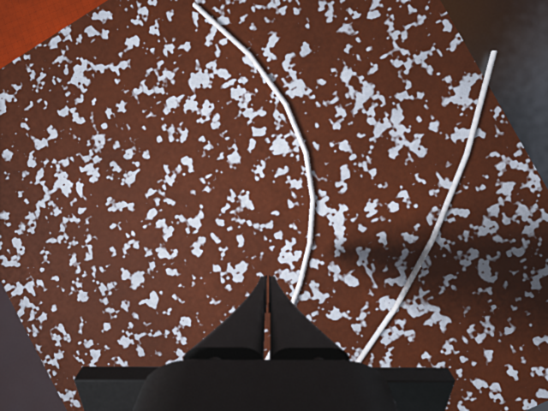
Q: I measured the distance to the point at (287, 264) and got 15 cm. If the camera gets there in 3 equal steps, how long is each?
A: 5 cm
